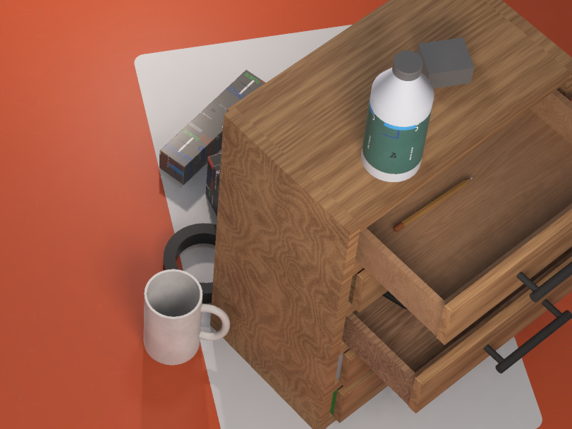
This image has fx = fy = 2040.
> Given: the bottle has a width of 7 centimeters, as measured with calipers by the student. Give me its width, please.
7 centimeters.
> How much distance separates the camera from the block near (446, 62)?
Roughly 249 centimeters.
